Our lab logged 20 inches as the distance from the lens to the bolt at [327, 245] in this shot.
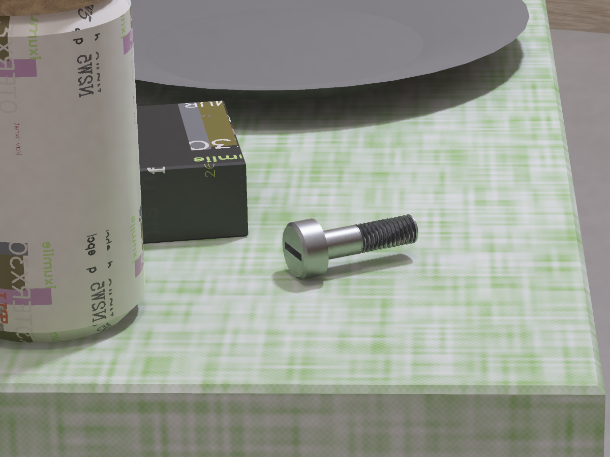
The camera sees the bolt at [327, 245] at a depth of 20 inches.
